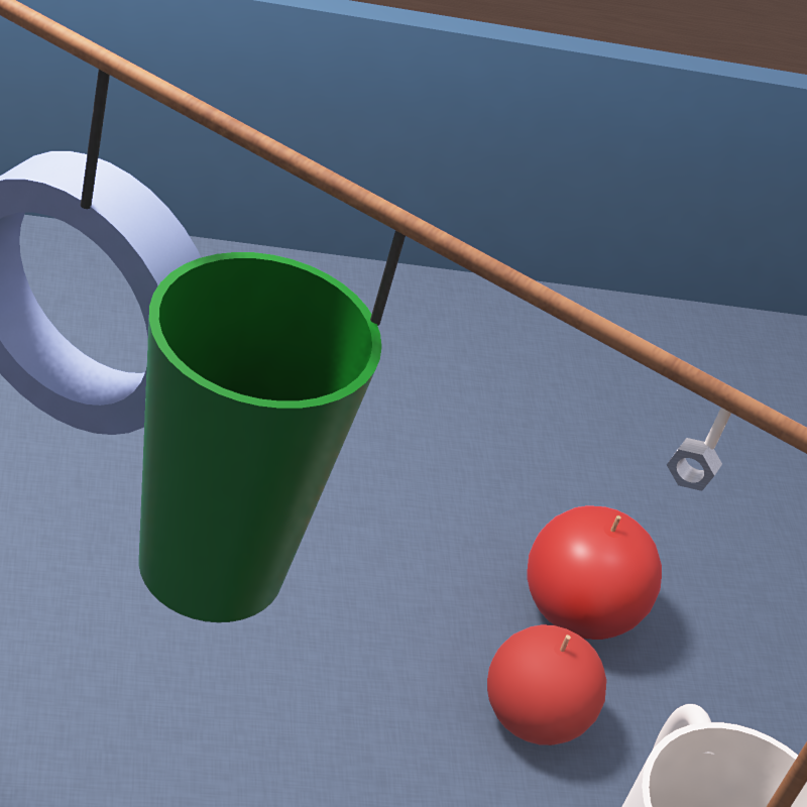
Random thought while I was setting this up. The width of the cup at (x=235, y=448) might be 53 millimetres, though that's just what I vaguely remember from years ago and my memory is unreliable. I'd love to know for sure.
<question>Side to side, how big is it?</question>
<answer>62 millimetres</answer>
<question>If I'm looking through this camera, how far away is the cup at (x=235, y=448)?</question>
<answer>530 millimetres</answer>
